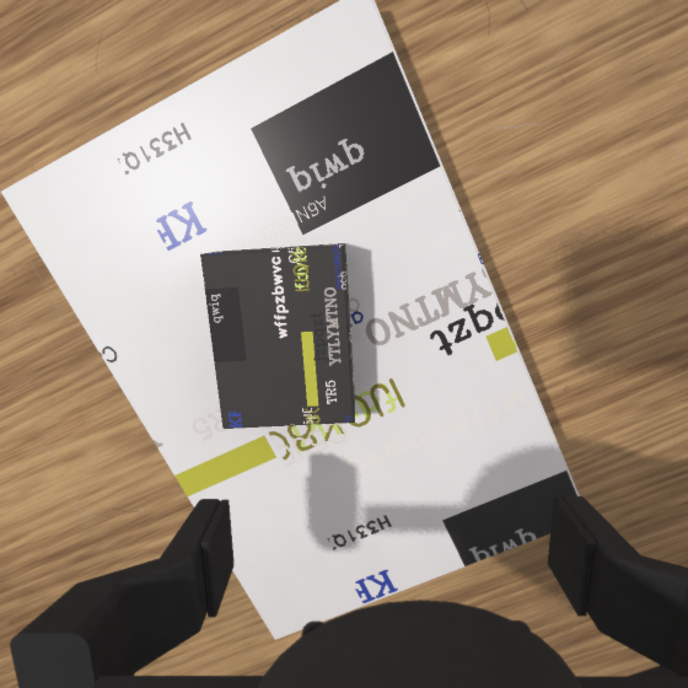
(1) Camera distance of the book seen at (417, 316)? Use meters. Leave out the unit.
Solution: 0.187
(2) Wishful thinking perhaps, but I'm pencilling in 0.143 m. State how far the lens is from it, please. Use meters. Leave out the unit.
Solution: 0.187
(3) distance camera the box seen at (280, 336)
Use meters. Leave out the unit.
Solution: 0.168
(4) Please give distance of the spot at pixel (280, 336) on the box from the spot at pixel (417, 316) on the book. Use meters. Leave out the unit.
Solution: 0.055
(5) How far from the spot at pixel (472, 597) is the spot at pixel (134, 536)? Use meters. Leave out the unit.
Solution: 0.171
